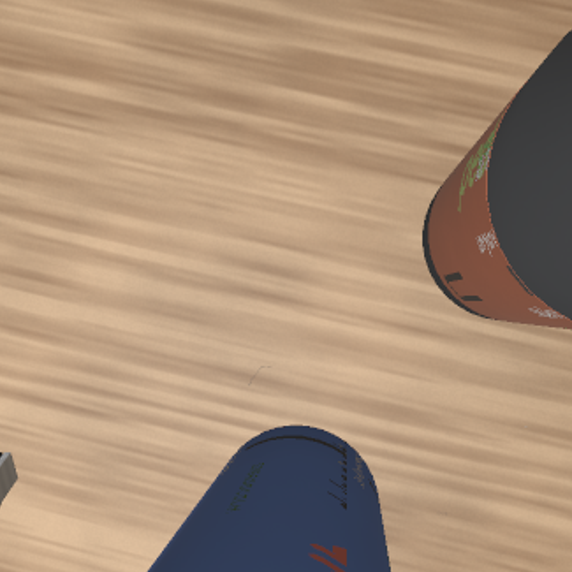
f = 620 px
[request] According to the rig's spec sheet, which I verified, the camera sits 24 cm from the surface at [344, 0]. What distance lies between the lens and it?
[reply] 24 cm
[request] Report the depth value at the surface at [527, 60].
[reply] About 23.3 cm
